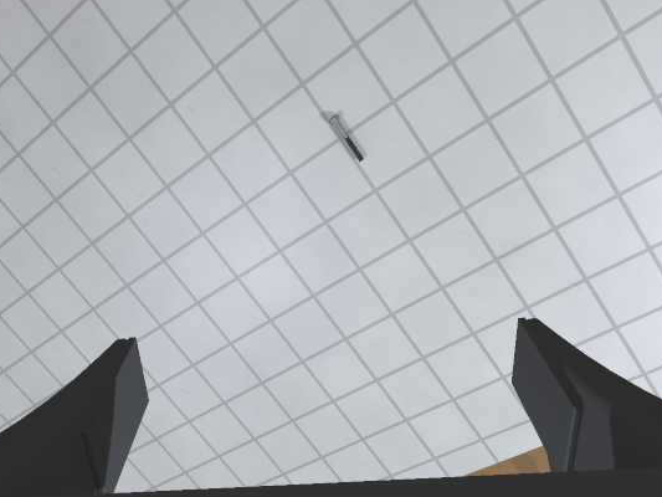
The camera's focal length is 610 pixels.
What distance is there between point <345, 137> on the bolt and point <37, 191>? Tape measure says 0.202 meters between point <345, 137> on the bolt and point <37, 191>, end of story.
0.202 meters, as you mentioned.

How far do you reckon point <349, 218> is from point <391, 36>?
I get 0.099 meters.

